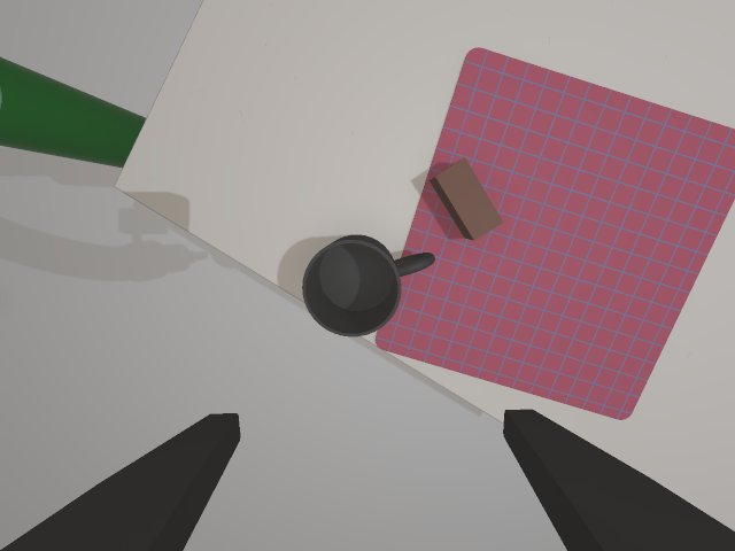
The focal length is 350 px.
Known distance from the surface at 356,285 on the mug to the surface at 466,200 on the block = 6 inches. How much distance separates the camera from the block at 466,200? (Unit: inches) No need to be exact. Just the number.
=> 14
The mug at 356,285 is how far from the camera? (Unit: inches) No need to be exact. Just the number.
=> 16
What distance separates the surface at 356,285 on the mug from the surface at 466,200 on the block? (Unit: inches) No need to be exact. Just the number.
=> 6
